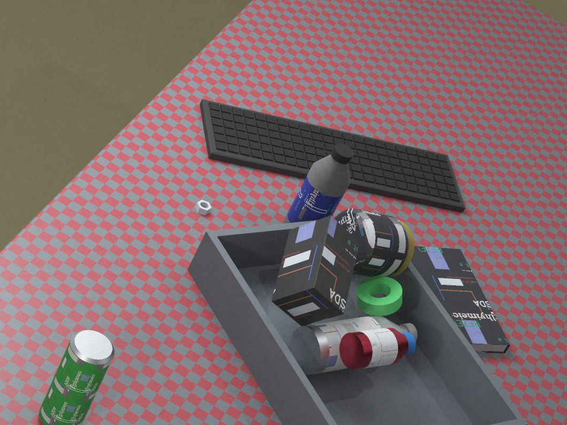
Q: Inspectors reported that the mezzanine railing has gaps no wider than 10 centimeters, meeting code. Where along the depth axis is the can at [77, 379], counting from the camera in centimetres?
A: Around 186 centimeters
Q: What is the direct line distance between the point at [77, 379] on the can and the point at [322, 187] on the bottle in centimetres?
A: Around 59 centimeters
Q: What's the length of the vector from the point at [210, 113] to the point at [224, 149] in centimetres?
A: Around 8 centimeters
